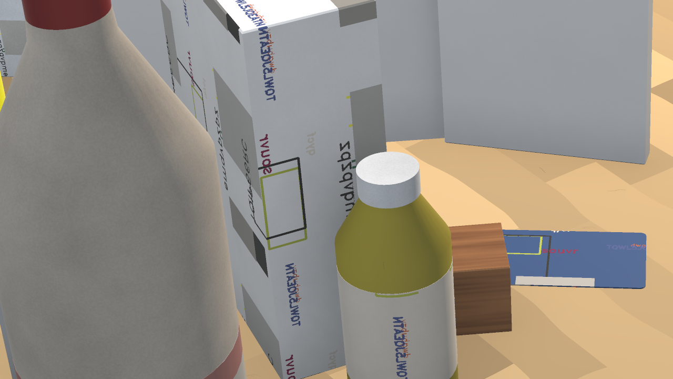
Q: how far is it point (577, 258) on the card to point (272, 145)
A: Point (577, 258) on the card and point (272, 145) are 9 inches apart.
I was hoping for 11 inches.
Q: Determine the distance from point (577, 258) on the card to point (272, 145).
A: The straight-line distance between point (577, 258) on the card and point (272, 145) is 9 inches.
